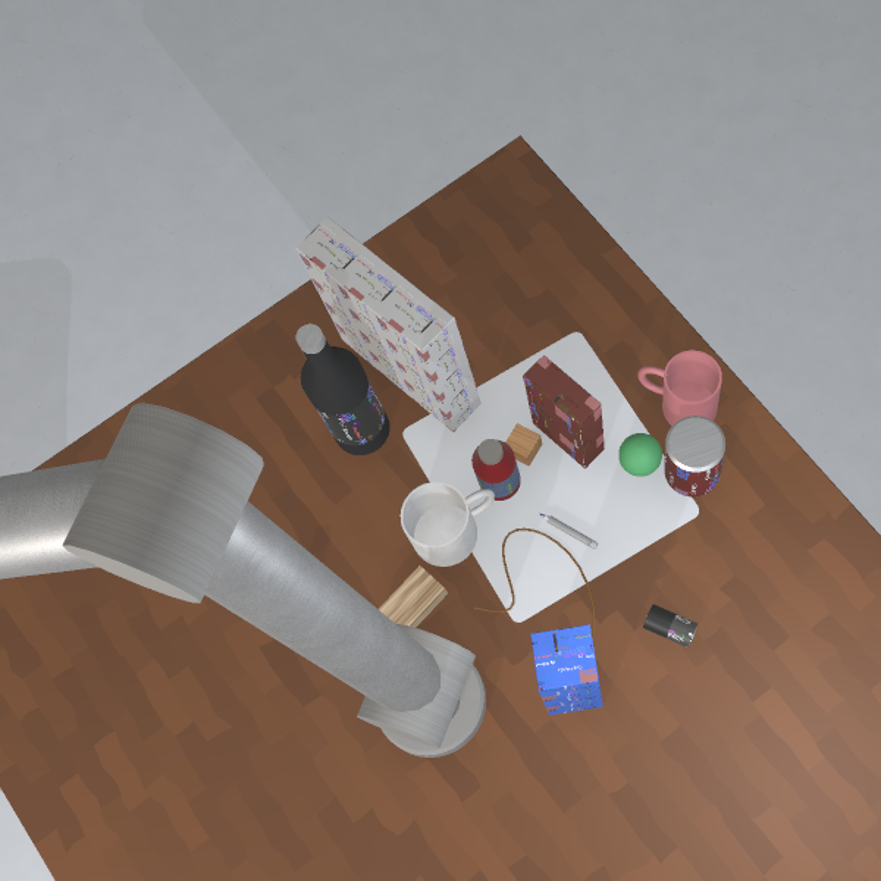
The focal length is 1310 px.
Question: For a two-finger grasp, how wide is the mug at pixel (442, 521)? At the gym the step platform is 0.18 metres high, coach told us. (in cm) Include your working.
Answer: Depth ≈ 164.5 cm
Edge pixels: (403, 503), (476, 533)
Apparent size = √((476 - 403)² + (533 - 503)²) = 79 px
Actual size = depth × apparent size / focal length = 164.5 × 79 / 1310 = 9.9 cm
